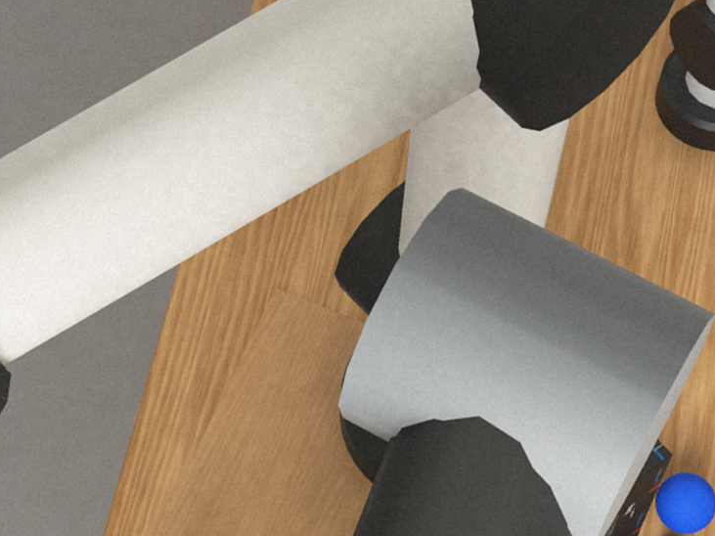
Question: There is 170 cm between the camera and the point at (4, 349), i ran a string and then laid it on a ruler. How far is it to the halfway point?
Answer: 85 cm

